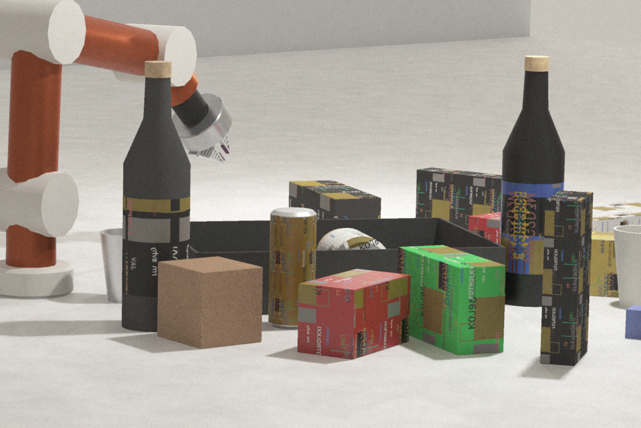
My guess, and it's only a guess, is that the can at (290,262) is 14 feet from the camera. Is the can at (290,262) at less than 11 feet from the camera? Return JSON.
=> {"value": true}
